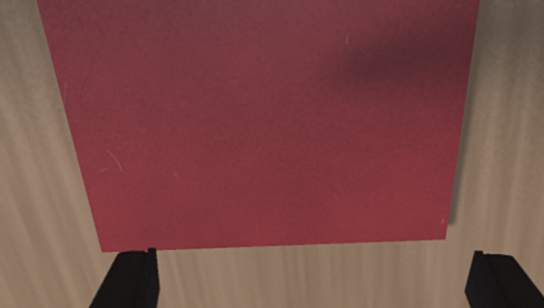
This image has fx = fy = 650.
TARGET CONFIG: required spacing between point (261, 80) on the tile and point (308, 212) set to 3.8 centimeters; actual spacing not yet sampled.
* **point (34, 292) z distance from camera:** 20.3 centimeters
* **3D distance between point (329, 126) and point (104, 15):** 6 centimeters
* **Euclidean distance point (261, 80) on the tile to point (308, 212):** 4.3 centimeters
